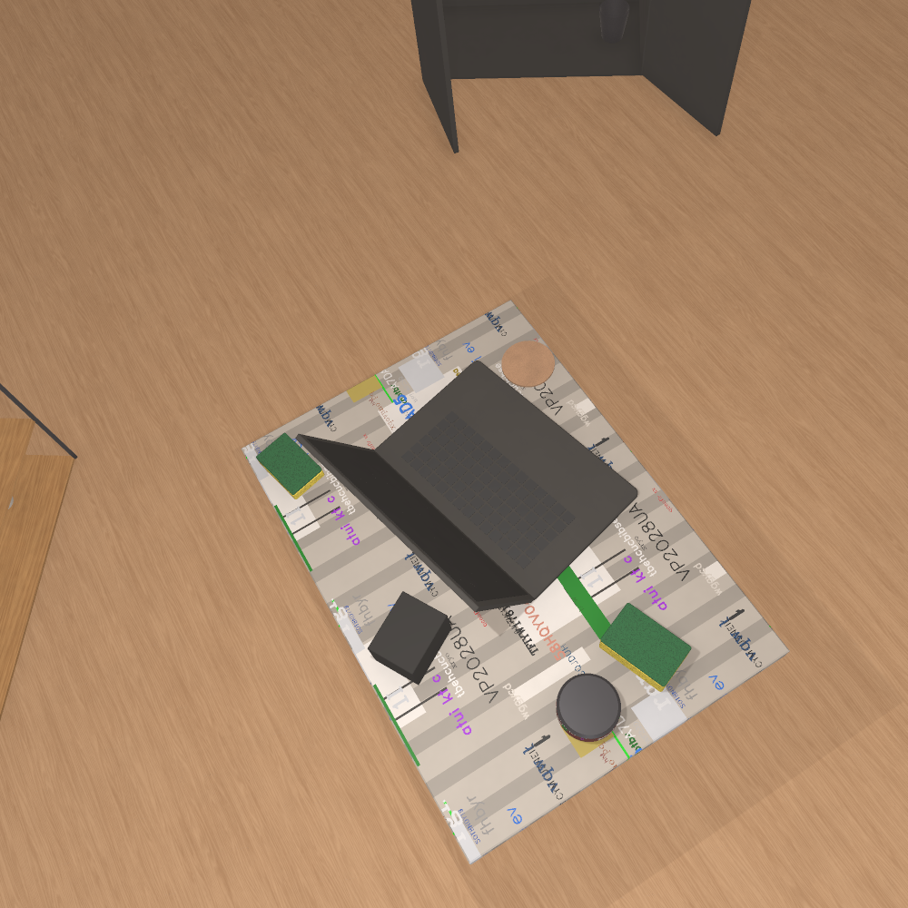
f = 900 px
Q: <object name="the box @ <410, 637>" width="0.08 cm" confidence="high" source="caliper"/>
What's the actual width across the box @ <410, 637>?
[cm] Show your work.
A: 0.08 cm can't be right, so I'll go by the picture.
Distance ≈ 122.3 cm
Endpoints: (384, 622), (437, 653)
Size in the image = sqrt((437 - 384)^2 + (653 - 622)^2) = 61 px
Real size = distance * size in the image / focal length = 122.3 * 61 / 900 = 8.3 cm
